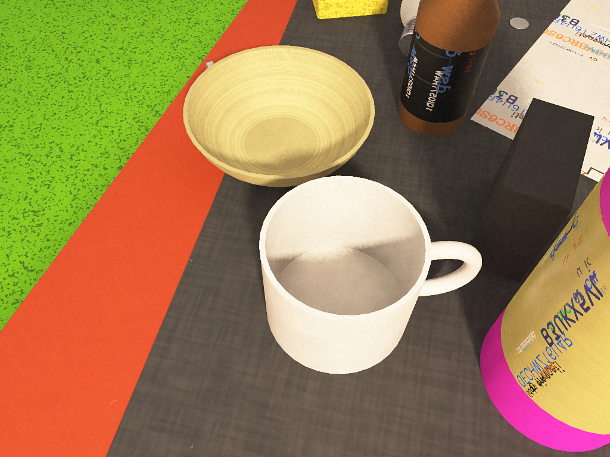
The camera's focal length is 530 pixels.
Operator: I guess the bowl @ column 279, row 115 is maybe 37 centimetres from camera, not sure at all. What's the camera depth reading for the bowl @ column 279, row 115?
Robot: approx. 43.3 centimetres
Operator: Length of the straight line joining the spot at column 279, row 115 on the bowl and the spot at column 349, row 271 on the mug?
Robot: approx. 15.6 centimetres
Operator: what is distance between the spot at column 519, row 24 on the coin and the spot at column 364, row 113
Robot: approx. 22.9 centimetres
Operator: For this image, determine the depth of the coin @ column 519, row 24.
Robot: approx. 51 centimetres
